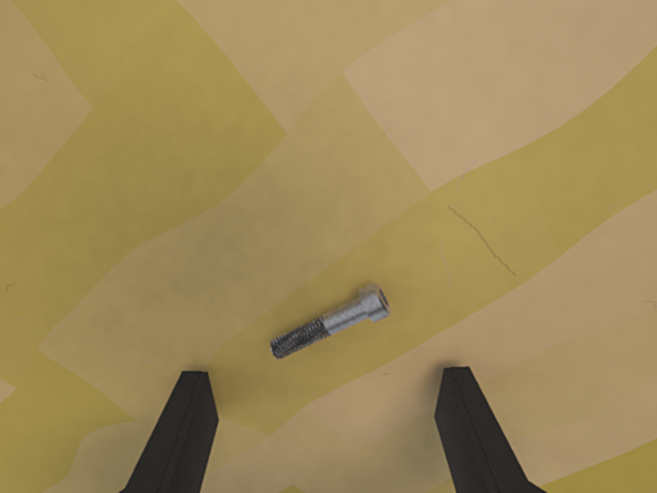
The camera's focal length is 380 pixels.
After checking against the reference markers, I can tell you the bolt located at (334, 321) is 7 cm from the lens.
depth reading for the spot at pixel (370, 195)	6 cm
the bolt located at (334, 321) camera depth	7 cm
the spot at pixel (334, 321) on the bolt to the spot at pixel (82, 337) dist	5 cm
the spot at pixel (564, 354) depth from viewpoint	8 cm
